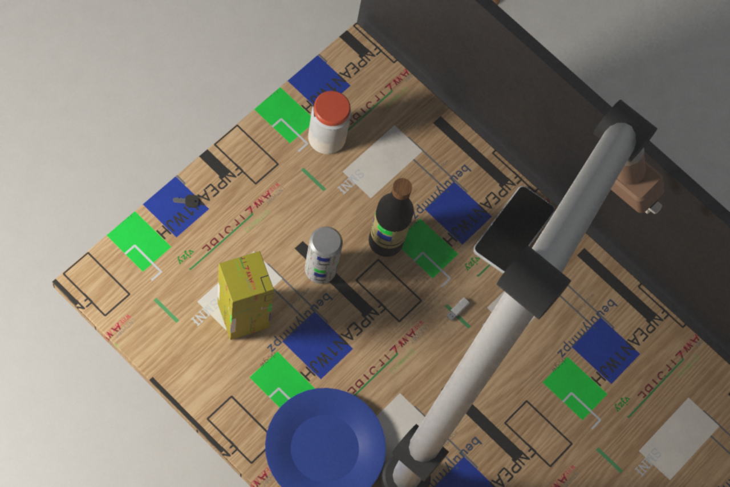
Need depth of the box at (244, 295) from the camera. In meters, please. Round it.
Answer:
2.3
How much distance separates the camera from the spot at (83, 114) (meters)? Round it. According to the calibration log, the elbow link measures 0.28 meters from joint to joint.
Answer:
3.5
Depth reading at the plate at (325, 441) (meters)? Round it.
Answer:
2.5
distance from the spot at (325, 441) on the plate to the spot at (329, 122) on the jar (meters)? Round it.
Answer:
0.5
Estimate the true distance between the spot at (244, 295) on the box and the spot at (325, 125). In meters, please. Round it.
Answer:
0.4
